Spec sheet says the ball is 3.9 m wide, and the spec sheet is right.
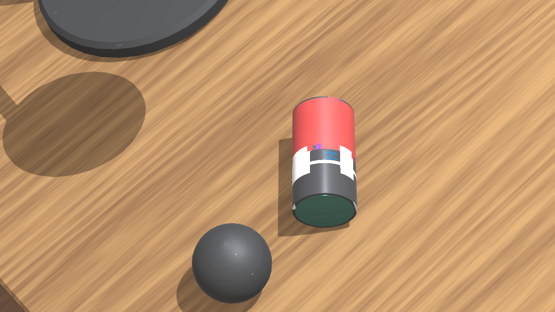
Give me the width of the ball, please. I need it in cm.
About 3.9 cm, going by the photo. Is 3.9 m a typo?
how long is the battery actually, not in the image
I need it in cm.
About 6.8 cm
